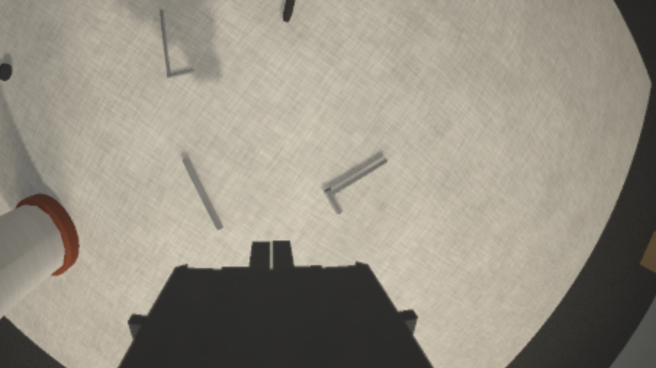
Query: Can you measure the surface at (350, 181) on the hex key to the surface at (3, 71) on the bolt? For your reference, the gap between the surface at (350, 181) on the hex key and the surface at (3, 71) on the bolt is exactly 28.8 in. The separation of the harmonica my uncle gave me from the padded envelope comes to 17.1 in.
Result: 28.8 in
